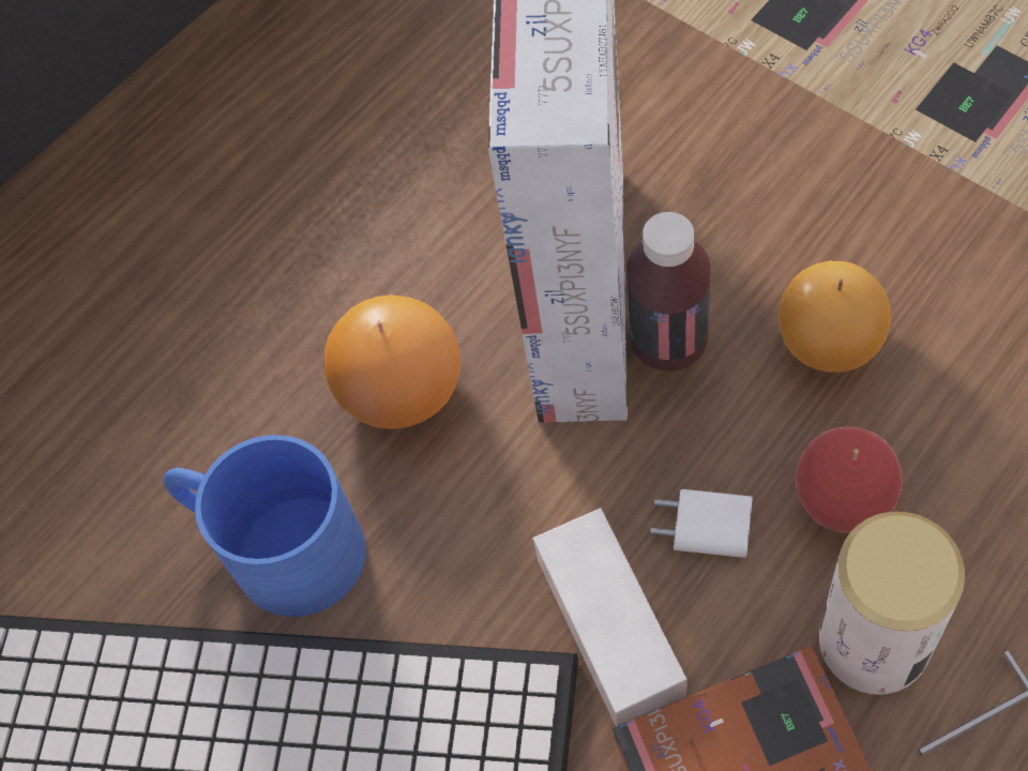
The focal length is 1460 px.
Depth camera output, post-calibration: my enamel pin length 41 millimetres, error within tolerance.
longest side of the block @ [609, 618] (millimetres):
119
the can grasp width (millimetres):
63
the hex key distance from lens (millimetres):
841
